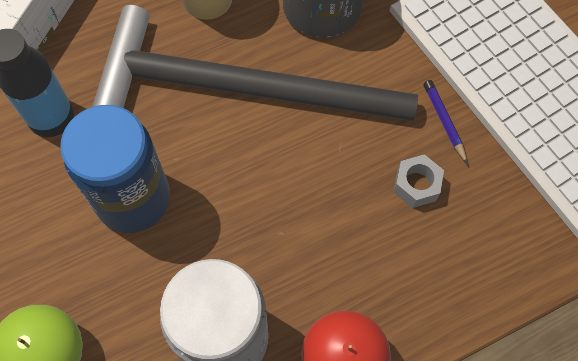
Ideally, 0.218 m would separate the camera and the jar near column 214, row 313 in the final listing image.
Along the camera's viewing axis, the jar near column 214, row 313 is 0.504 m out.
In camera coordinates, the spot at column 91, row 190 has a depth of 0.552 m.
